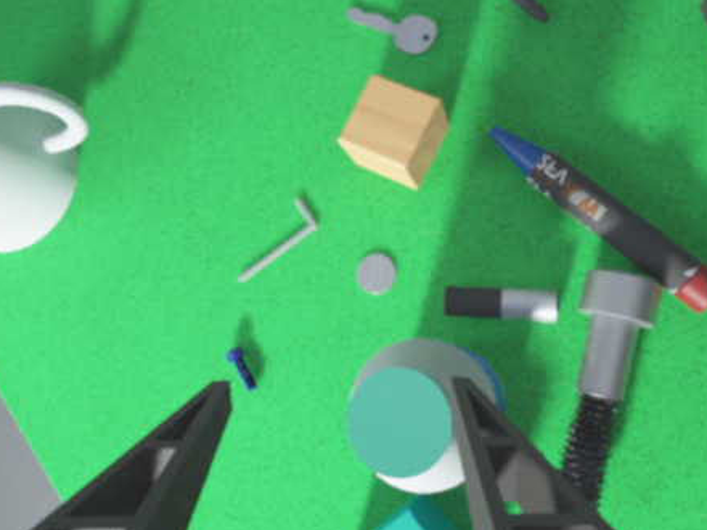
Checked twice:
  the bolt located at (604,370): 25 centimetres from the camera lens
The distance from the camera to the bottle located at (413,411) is 17.2 centimetres.
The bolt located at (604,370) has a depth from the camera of 25 centimetres.
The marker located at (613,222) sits 26.5 centimetres from the camera.
